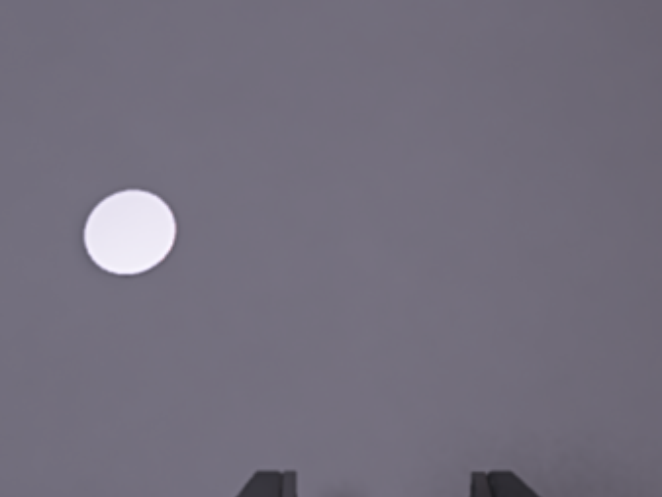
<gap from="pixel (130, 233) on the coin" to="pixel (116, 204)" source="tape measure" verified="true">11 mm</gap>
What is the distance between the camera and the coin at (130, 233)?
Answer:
The depth is 282 mm.
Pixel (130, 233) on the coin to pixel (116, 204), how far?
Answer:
You said it's 11 mm.
